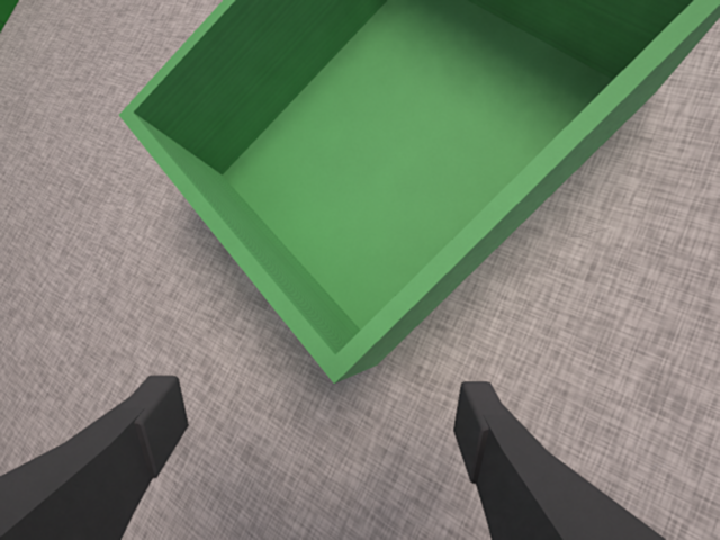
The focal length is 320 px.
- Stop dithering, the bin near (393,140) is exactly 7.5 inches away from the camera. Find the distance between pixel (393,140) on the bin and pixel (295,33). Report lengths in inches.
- 3.2 inches.
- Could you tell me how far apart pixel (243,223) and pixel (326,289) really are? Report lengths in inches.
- 2.3 inches.
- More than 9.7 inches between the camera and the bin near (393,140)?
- No.
